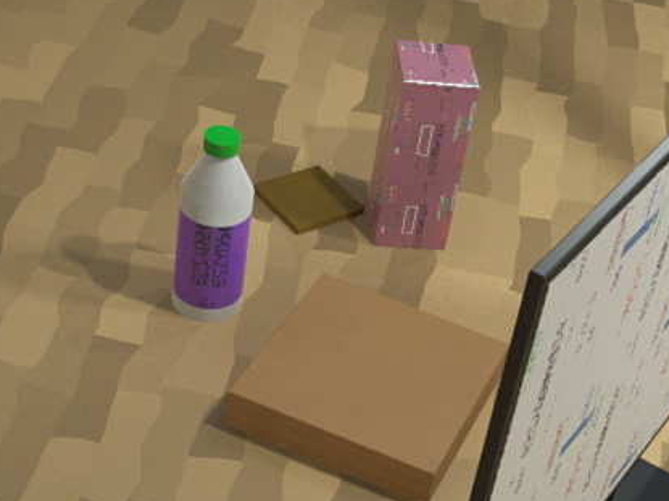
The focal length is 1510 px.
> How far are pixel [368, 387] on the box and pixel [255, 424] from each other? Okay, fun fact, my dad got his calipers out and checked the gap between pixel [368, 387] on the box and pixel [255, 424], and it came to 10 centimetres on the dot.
10 centimetres
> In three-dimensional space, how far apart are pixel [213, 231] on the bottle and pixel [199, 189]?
4 centimetres
